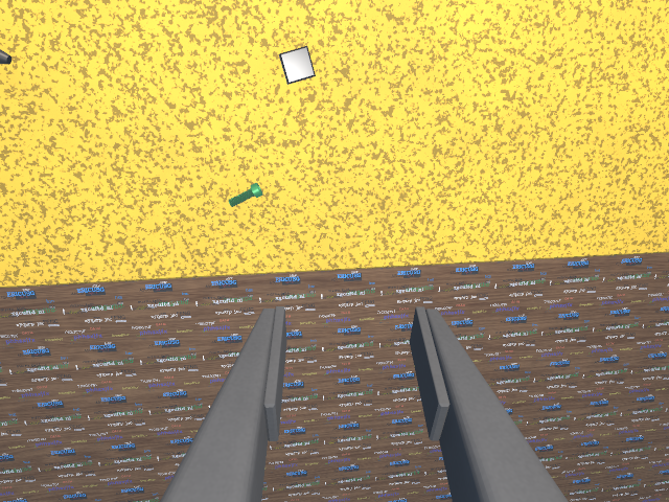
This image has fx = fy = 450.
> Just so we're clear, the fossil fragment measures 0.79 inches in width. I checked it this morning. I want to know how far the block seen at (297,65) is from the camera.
approx. 14 inches
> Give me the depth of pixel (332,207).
approx. 16 inches
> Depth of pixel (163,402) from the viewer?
approx. 60 inches
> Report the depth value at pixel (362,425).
approx. 65 inches
